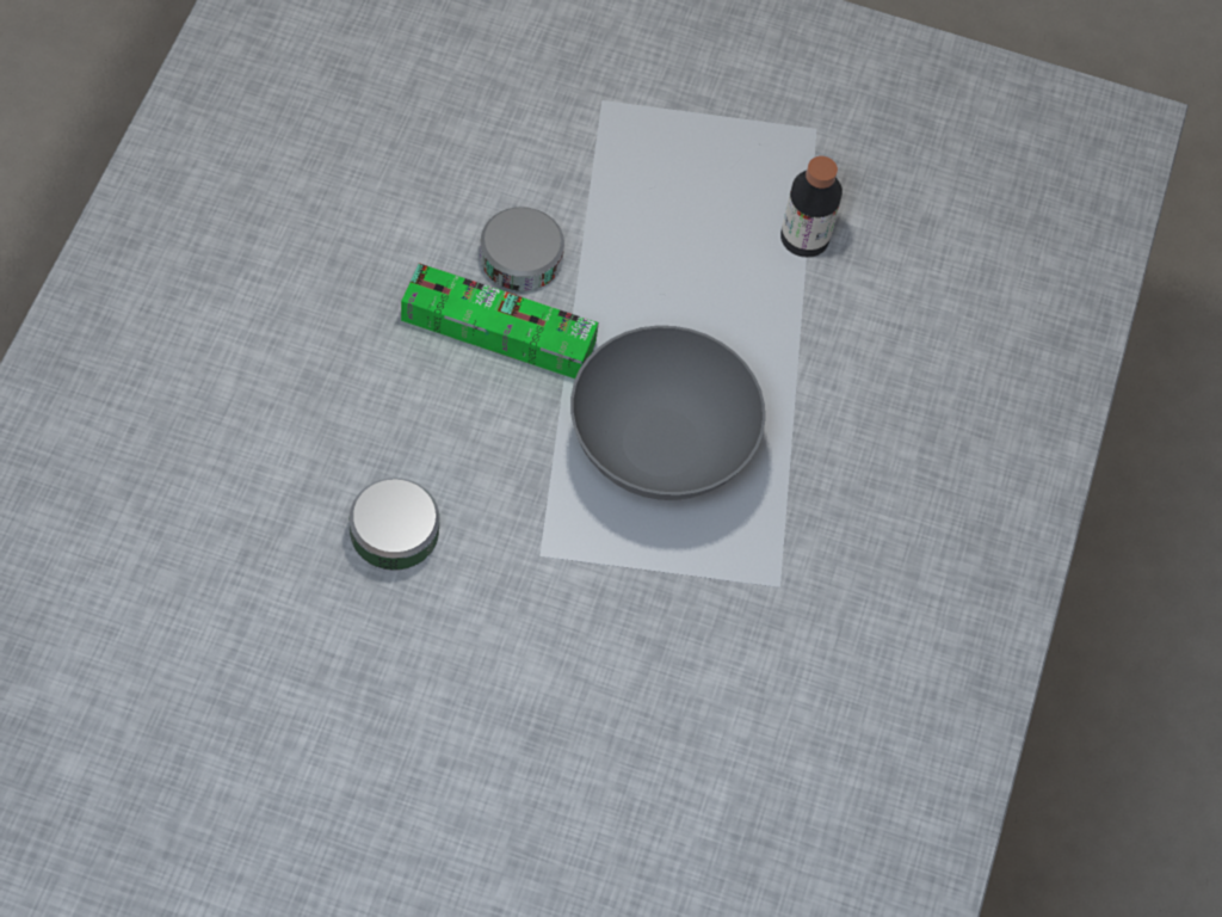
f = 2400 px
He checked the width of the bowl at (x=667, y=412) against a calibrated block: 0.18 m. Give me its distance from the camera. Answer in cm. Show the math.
Physical size = 18.0 cm (from the question)
Edges: (601, 345), (732, 477)
Size in the image = sqrt((732 - 601)**2 + (477 - 345)**2) = 186 px
Depth = focal length * physical size / size in the image = 2400 * 18.0 / 186 = 232.3 cm
